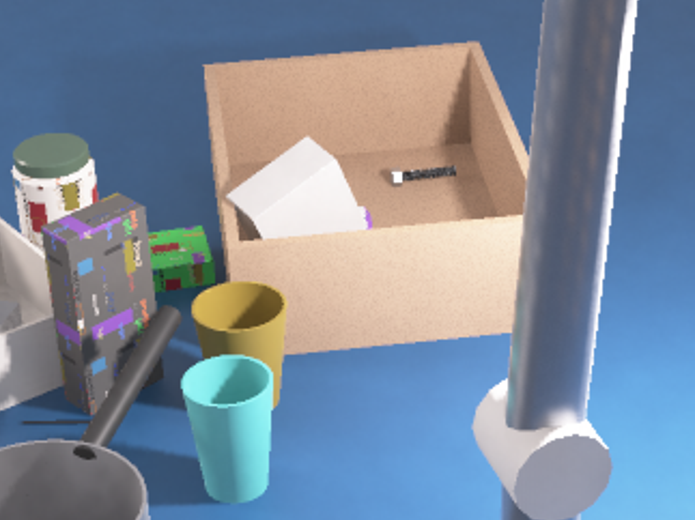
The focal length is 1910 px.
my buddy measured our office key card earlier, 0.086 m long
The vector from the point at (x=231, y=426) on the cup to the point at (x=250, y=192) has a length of 0.32 m.
